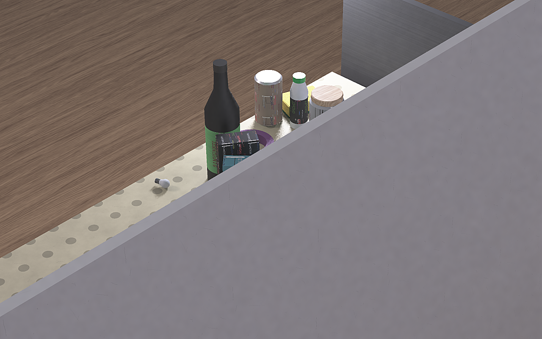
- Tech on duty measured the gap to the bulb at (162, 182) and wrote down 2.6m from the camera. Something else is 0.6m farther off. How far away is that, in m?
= 3.2
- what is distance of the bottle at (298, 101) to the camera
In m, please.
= 2.8
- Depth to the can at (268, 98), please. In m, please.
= 2.8
